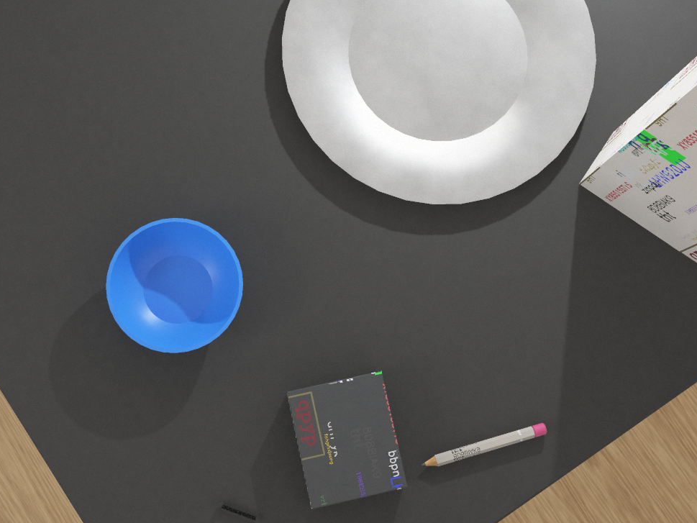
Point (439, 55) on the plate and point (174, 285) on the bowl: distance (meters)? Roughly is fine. 0.29 metres
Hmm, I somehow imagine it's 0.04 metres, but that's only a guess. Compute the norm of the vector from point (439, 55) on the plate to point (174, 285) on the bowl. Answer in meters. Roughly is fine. 0.29 metres
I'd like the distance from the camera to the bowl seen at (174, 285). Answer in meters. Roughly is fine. 0.93 metres
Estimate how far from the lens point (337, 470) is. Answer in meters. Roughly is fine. 0.89 metres
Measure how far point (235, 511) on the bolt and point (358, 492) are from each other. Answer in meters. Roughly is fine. 0.1 metres
